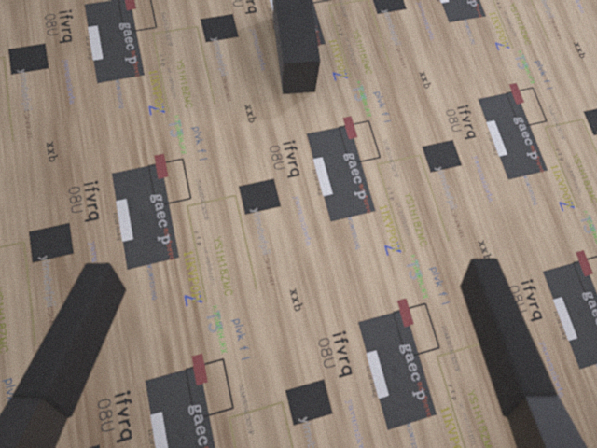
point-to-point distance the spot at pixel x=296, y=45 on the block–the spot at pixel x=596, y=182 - 29 centimetres
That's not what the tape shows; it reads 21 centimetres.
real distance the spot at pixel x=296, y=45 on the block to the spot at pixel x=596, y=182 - 21 centimetres
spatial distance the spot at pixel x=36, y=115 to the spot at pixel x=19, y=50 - 5 centimetres
